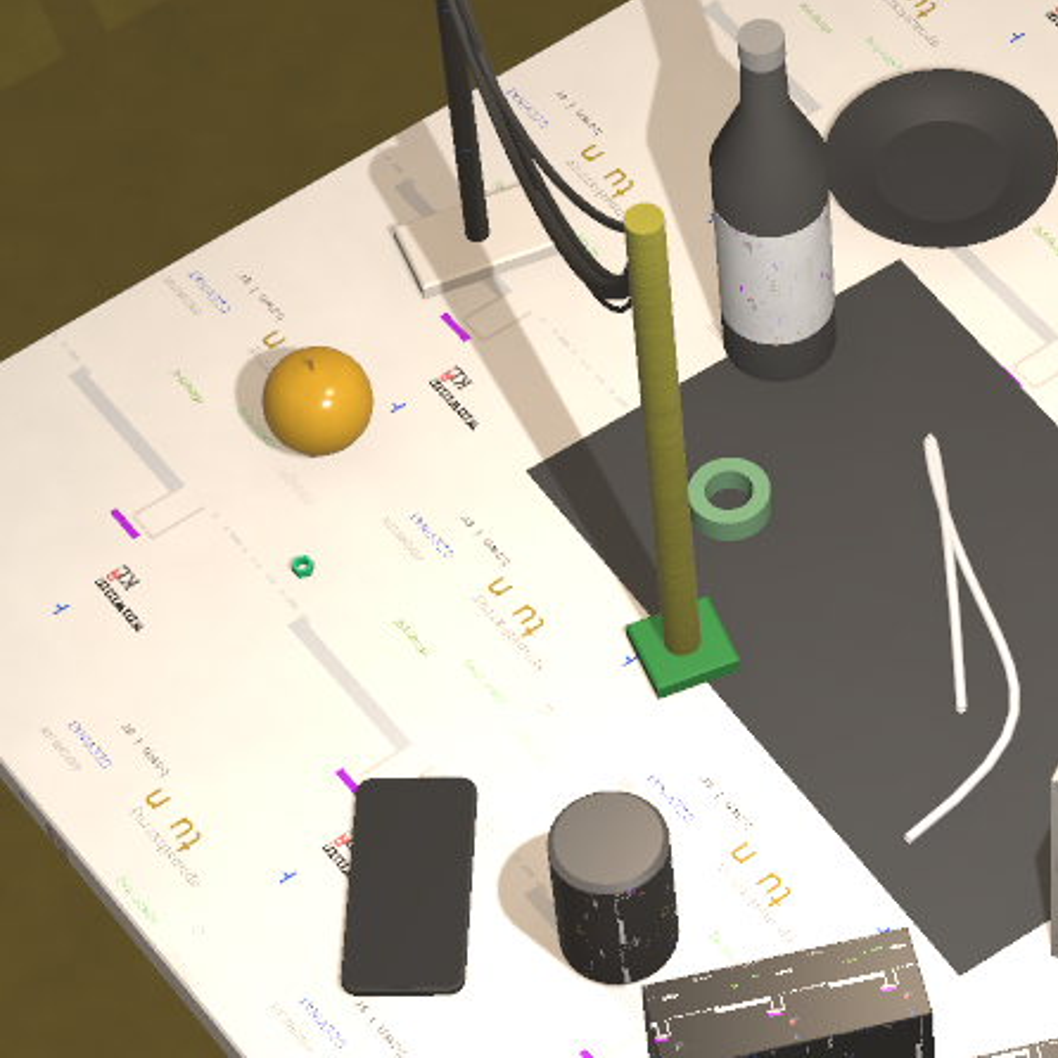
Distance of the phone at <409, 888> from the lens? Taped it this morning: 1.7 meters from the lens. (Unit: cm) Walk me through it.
Depth = 170.0 cm (your figure)
So the depth is 170.0 cm.
